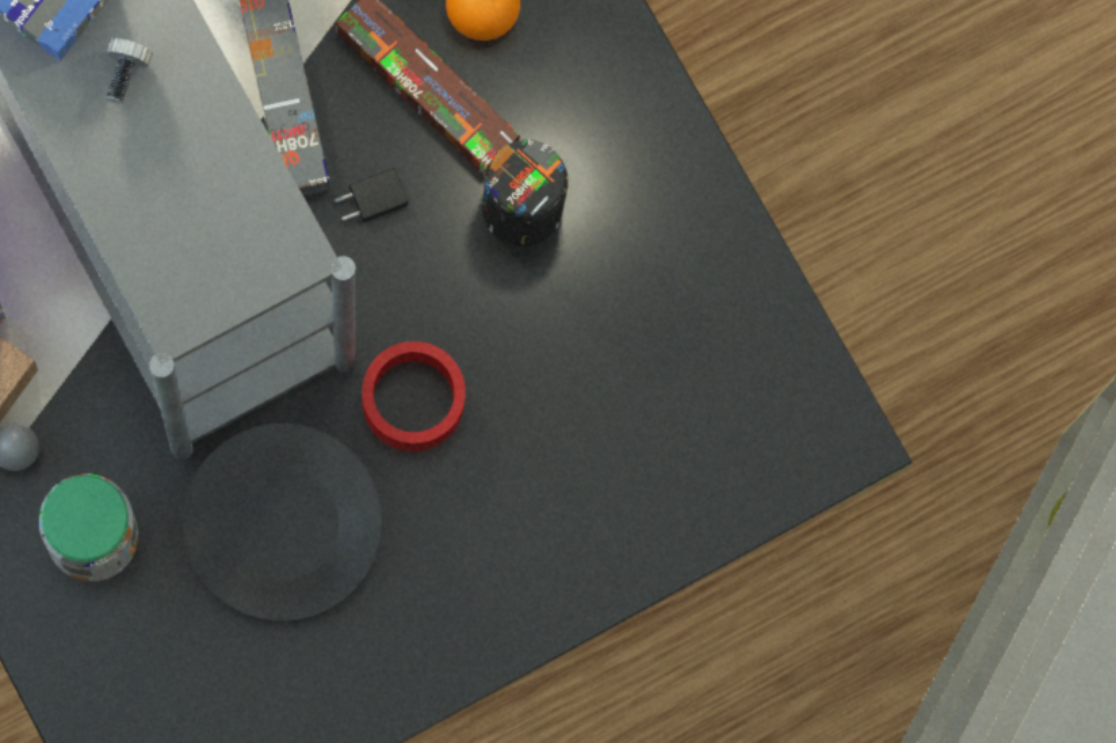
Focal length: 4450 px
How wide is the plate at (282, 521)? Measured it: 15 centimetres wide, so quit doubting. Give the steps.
Physical size = 15.0 cm (your figure)
There's nothing to calculate: the width is 15.0 cm.
